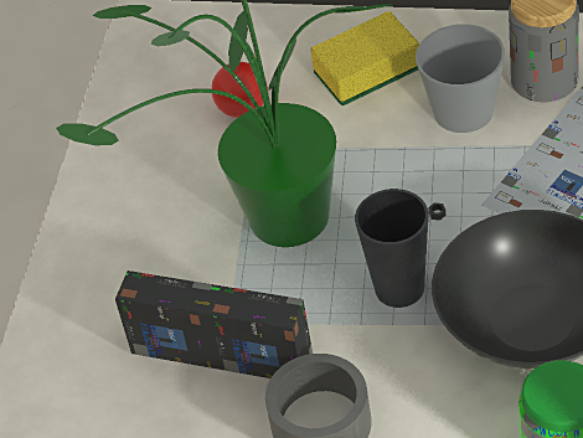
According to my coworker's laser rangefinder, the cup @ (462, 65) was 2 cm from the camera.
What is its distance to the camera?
2 cm can't be right. It looks like about 2 metres.
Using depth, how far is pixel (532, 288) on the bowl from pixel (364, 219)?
Approx. 0.2 metres.
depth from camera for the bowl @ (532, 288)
Approx. 1.8 metres.
